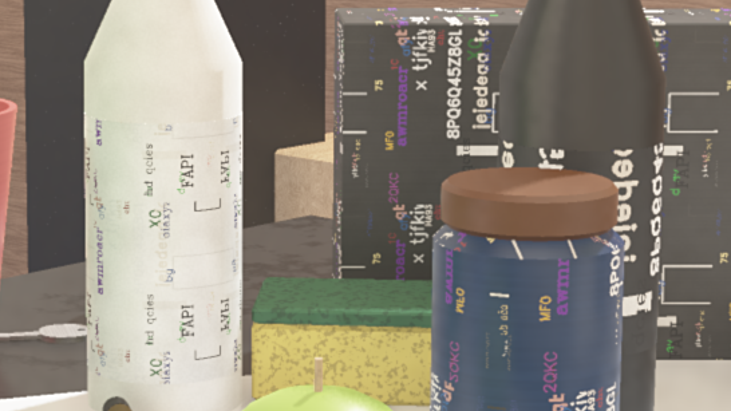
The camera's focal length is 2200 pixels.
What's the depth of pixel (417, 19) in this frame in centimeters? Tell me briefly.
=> I'd estimate 92.6 centimetres.
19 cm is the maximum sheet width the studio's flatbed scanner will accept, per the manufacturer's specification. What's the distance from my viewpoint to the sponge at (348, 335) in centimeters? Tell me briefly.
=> Estimated at 86.6 centimetres.
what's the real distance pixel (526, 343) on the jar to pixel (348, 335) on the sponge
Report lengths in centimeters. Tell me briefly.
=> 15.9 centimetres or so.
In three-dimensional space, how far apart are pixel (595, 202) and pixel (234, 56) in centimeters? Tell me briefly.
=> Around 18.3 centimetres, point to point.
